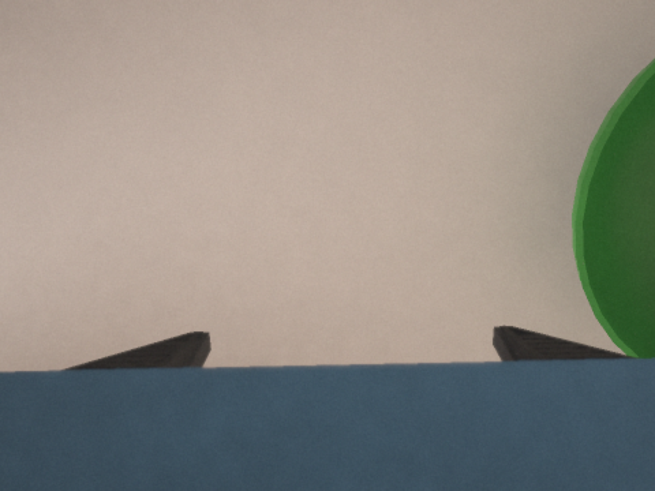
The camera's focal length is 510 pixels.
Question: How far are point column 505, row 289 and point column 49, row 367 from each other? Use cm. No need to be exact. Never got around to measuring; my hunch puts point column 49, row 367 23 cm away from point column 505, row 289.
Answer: I get 26 cm.

